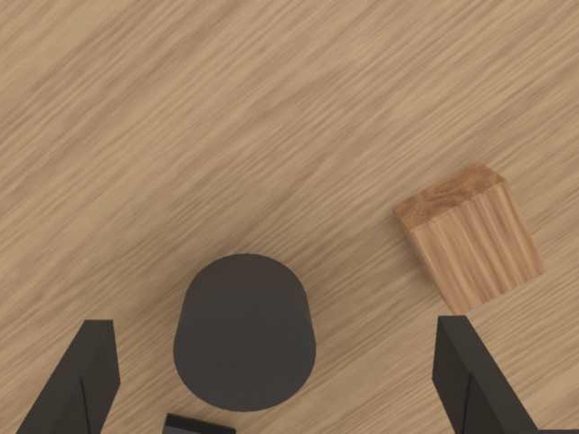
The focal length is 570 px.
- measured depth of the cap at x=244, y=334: 20 cm
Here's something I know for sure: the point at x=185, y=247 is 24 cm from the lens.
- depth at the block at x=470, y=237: 21 cm
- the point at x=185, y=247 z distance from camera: 24 cm
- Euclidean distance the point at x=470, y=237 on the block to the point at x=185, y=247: 12 cm
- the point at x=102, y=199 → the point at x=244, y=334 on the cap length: 8 cm
